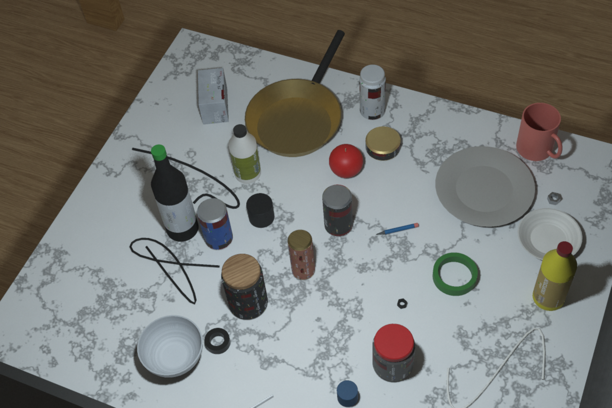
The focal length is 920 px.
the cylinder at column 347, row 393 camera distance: 1.9 m.
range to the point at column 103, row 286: 2.1 m.
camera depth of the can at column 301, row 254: 2 m.
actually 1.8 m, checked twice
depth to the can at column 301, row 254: 1.8 m.
